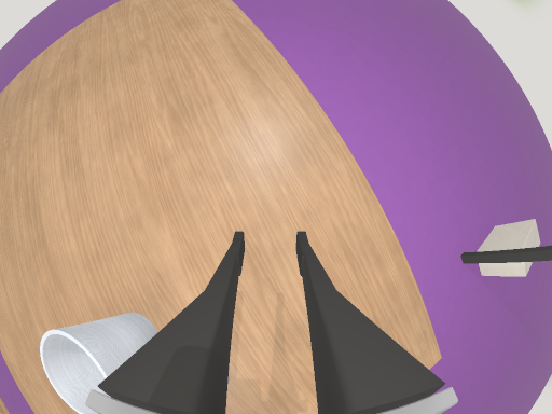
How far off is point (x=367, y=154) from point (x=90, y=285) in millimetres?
1151
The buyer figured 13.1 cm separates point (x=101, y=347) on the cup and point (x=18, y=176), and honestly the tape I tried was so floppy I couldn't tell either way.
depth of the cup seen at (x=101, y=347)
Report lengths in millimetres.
95
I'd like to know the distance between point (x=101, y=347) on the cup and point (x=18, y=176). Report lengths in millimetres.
321
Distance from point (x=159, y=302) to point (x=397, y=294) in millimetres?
243
